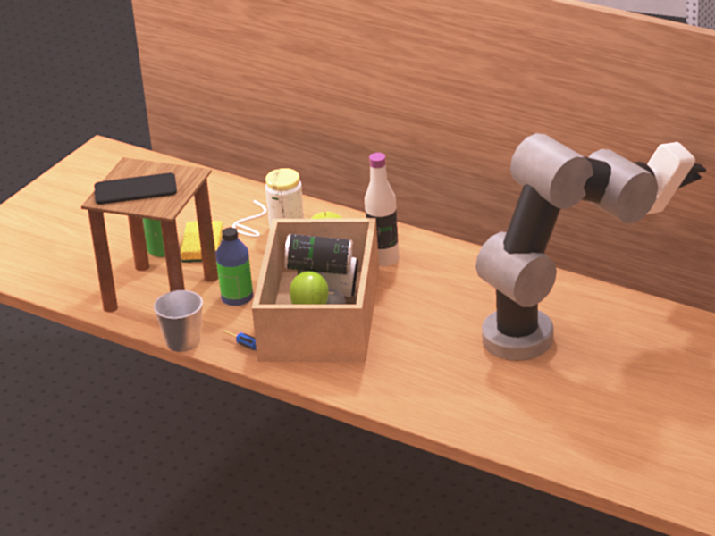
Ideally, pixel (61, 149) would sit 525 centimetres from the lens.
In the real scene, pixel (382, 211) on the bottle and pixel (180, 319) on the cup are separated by 46 centimetres, point to point.
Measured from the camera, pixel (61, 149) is 587 centimetres away.
